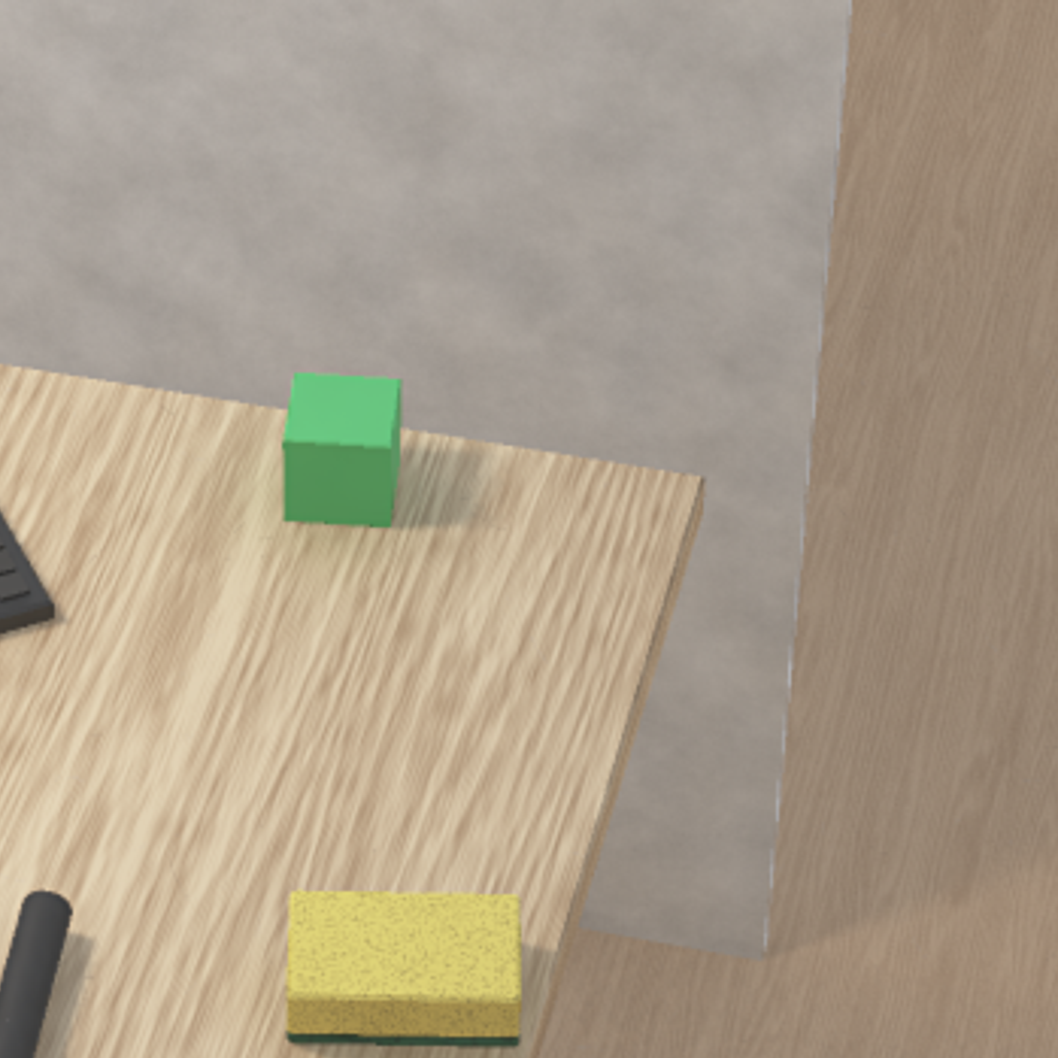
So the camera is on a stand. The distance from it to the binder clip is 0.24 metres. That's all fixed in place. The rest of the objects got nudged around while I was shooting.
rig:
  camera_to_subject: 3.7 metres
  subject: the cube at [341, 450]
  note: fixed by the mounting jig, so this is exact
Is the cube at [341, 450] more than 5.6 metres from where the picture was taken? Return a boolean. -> False
